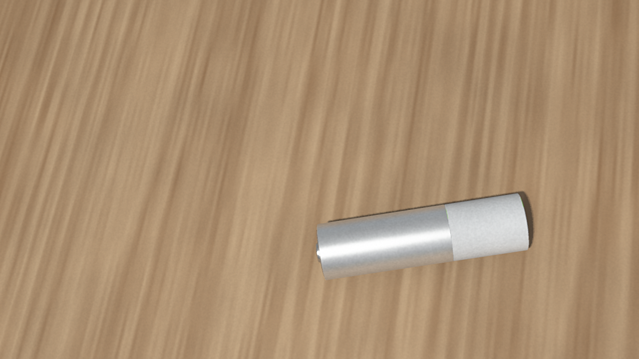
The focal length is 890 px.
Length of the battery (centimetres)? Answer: Approximately 6.5 centimeters.
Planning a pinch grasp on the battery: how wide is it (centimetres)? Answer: Maybe 1.8 centimeters.
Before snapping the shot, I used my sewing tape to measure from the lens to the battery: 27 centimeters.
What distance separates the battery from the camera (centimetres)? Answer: It's 27 centimeters, as stated.
